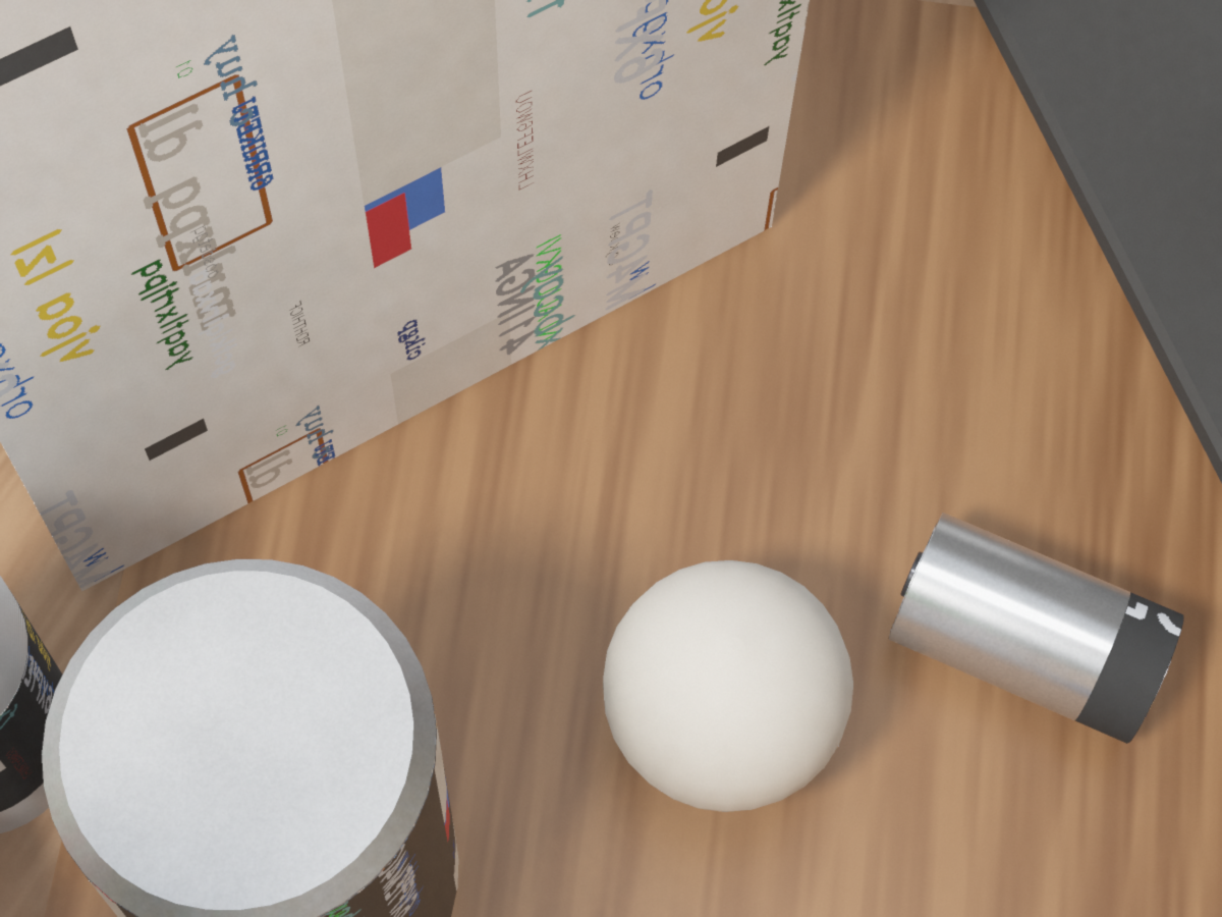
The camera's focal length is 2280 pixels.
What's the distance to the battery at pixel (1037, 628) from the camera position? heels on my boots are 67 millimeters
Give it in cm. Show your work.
True size ≈ 6.2 cm
Edges: (909, 574), (1161, 681)
Apparent size = sqrt((1161 - 909)^2 + (681 - 574)^2) = 274 px
Distance from the camera = focal length * true size / apparent size = 2280 * 6.2 / 274 = 51.6 cm
